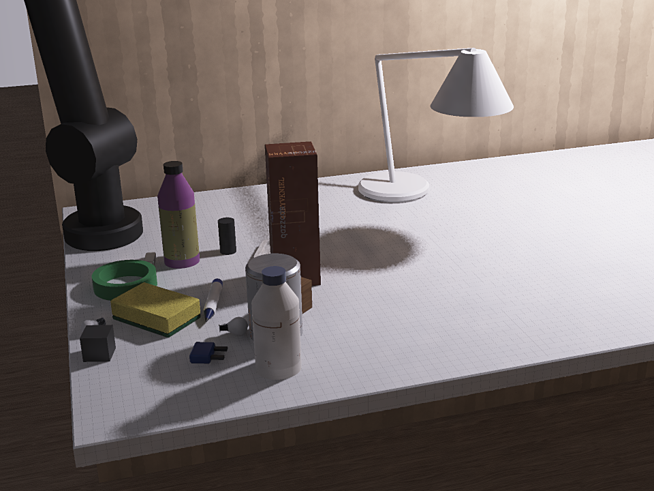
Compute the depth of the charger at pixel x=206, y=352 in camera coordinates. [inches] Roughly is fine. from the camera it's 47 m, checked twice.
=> It looks closer to 47 in, so I'd double-check that 47 m.
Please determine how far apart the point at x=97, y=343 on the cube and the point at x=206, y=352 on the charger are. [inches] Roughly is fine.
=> 6 in
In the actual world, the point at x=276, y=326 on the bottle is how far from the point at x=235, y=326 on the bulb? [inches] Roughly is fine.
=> 6 in
